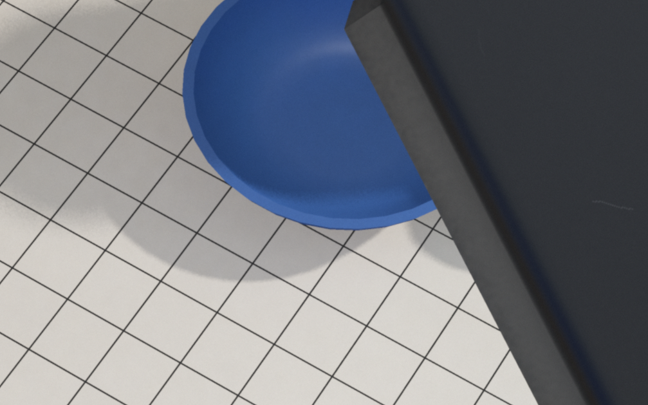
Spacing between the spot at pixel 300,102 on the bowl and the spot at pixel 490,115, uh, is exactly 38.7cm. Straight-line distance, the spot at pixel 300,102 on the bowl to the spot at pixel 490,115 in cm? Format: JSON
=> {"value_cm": 38.7}
